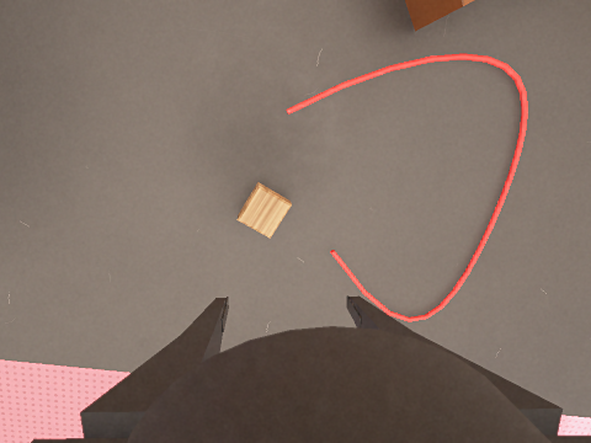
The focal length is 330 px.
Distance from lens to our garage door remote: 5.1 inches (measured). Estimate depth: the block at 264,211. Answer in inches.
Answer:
9 inches
